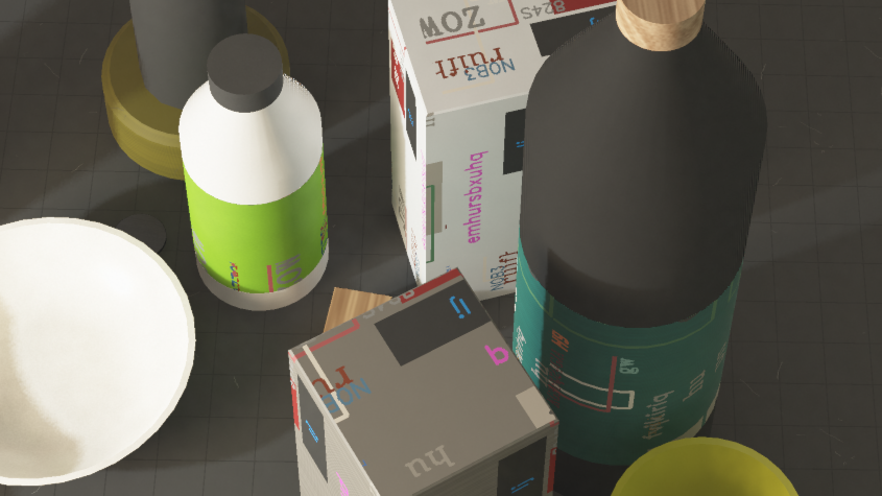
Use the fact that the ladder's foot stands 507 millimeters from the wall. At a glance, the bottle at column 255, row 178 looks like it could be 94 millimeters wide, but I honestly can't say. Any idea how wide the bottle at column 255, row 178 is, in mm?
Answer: 57 millimeters.
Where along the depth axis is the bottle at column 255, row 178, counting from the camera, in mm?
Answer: 1091 millimeters.
